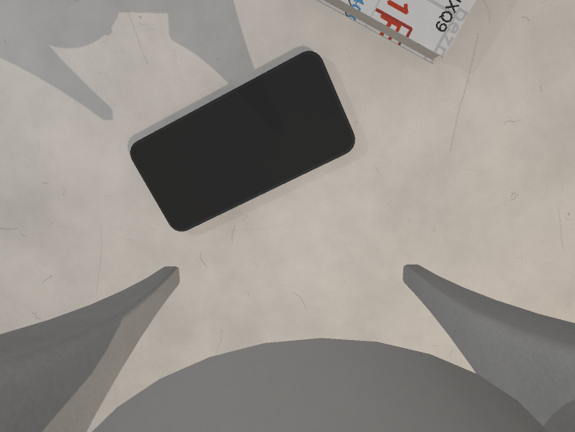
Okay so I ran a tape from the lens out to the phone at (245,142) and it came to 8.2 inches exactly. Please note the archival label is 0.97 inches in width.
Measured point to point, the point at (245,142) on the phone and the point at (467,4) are 6 inches apart.
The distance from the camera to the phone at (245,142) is 8.2 inches.
